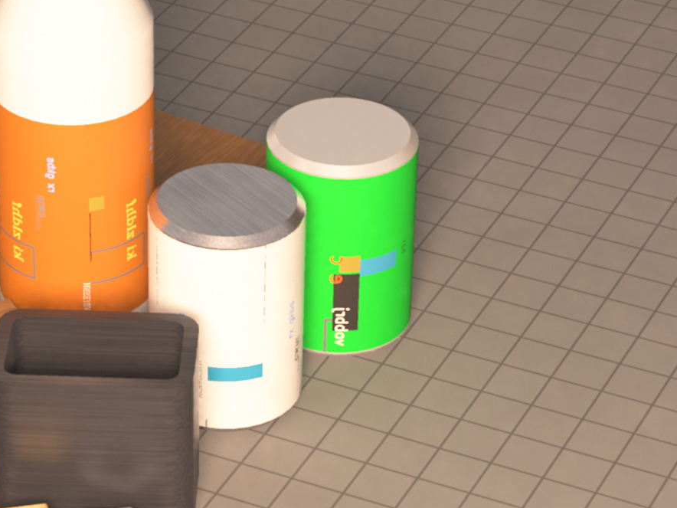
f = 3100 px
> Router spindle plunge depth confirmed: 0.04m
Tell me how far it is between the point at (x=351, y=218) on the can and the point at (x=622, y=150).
About 0.27m
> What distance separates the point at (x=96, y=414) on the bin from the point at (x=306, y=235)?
About 0.17m
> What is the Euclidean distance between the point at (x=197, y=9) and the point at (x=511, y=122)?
About 0.22m
